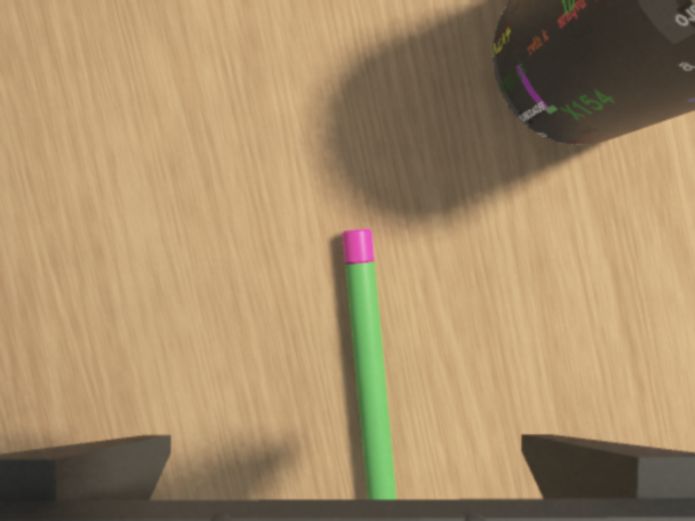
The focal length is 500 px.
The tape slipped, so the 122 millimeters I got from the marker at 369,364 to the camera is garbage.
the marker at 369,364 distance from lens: 201 millimeters
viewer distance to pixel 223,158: 207 millimeters
